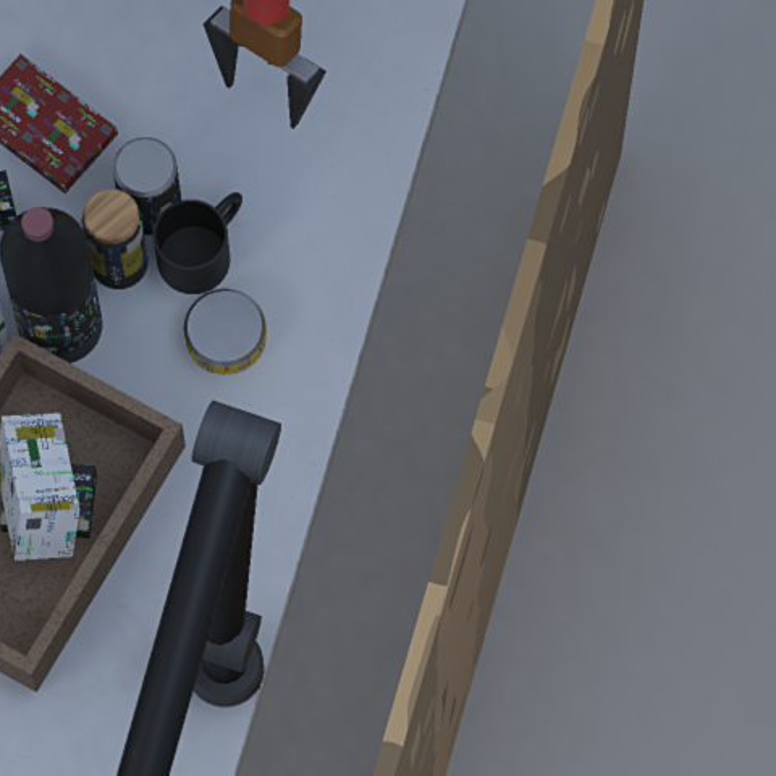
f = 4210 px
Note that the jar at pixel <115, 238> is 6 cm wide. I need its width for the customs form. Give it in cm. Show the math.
Real size = 6.0 cm (from the question)
No estimate is needed, so the answer is 6.0 cm.
